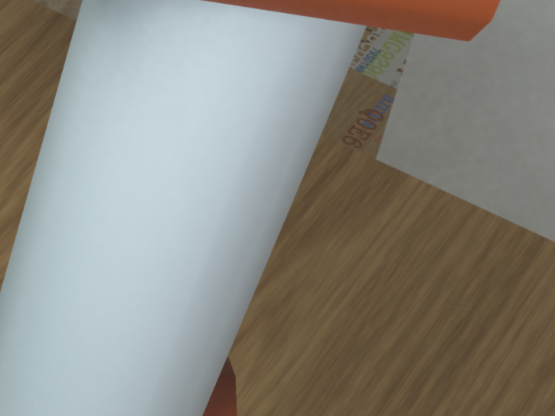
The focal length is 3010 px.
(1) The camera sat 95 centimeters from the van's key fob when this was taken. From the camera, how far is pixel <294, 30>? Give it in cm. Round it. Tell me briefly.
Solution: It's about 70 centimeters away.
